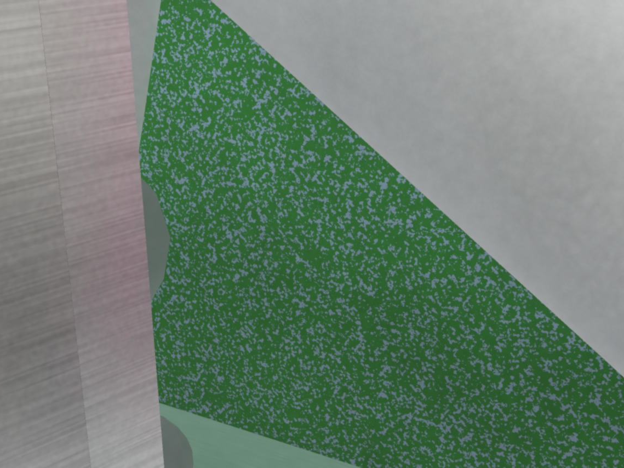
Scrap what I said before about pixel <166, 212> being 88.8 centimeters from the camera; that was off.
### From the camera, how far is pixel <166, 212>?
The depth of pixel <166, 212> is 66.2 centimeters.

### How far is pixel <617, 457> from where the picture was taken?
The distance between the lens and pixel <617, 457> is 54.8 centimeters.

